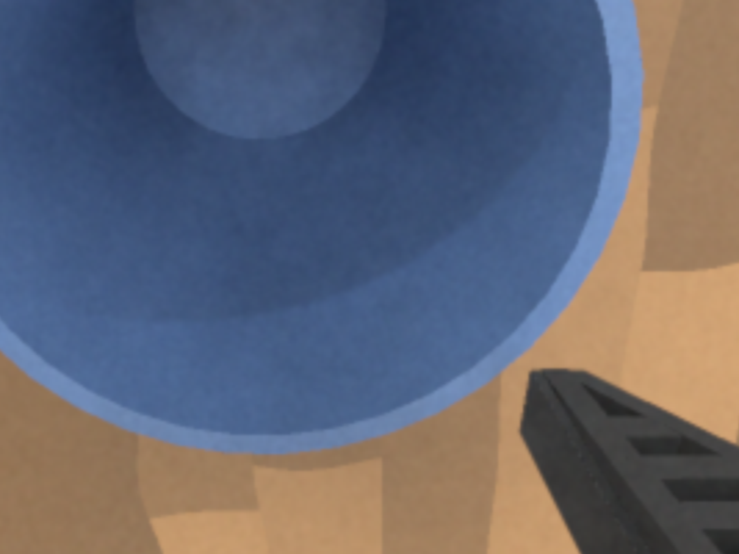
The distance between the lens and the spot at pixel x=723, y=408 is 21.9 centimetres.
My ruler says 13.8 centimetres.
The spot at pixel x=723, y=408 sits 13.8 centimetres from the camera.
